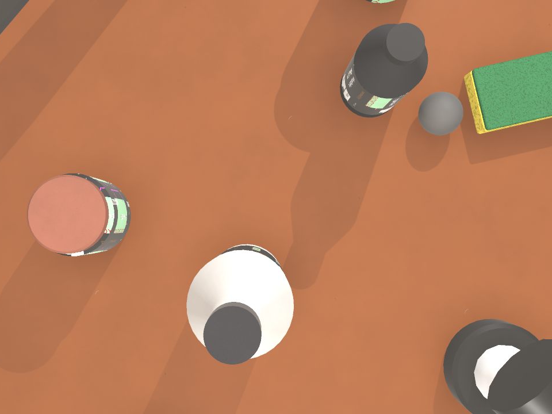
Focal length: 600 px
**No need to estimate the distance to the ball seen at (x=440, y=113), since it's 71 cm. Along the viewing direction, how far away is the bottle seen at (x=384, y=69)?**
60.4 cm.

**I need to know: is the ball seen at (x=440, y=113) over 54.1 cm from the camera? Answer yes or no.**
Yes.

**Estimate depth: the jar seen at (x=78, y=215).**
64.1 cm.

